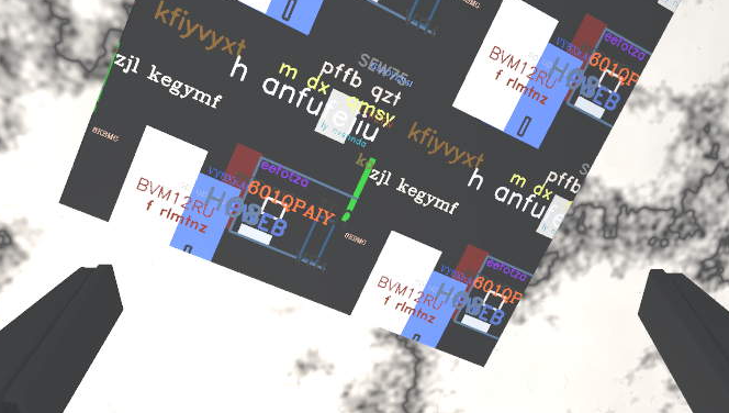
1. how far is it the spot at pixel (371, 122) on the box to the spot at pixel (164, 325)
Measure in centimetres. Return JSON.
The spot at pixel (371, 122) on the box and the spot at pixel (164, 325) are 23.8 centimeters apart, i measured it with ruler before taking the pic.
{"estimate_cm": 23.8}
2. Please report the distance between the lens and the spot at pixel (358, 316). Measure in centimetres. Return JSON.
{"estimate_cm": 32.3}
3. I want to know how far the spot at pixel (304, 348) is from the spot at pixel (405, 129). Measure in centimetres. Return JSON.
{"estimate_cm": 22}
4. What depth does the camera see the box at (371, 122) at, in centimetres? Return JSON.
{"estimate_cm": 30.1}
